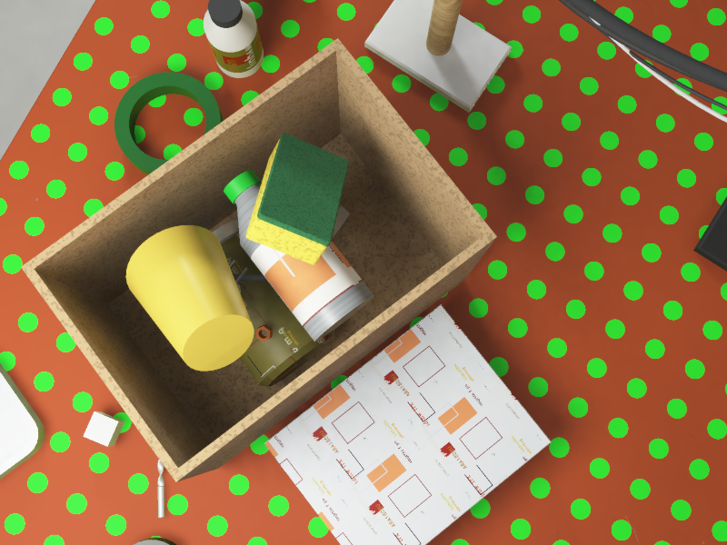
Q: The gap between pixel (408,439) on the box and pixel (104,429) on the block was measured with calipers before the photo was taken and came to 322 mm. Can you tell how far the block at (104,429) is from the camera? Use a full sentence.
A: In camera coordinates, the block at (104,429) has a depth of 1005 mm.
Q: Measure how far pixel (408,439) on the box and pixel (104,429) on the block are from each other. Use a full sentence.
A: As the crow flies, pixel (408,439) on the box to pixel (104,429) on the block is 322 mm.
